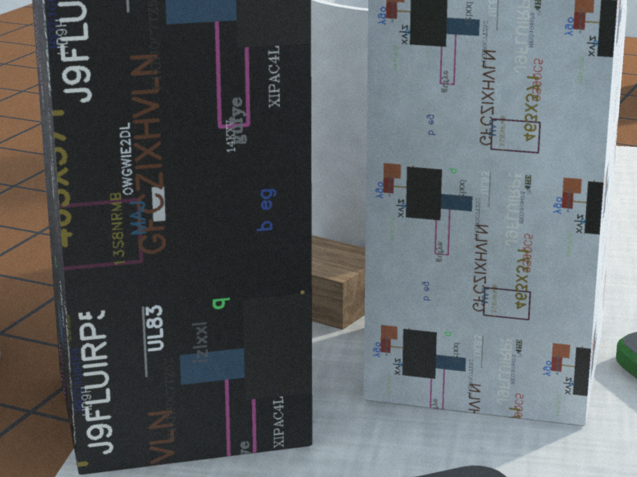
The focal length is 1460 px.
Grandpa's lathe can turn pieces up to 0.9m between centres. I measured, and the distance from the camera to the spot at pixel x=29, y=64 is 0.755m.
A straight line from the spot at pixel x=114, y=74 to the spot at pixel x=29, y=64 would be 0.432m long.
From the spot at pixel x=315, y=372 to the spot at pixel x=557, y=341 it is 0.076m.
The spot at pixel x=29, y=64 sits 0.755m from the camera.
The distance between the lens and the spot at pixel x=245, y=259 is 0.364m.
